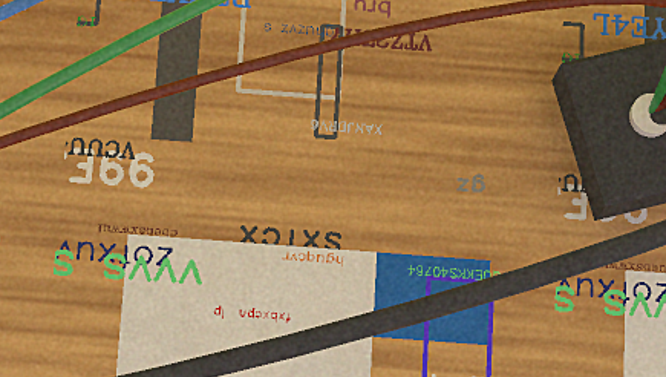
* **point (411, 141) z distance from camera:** 0.862 m
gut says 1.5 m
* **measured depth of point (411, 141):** 0.862 m
